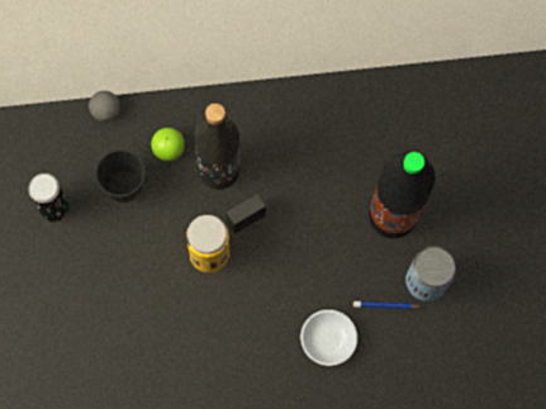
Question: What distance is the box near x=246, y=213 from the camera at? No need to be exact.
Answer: 7 feet

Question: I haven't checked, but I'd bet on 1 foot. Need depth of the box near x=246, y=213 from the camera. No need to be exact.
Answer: 7 feet

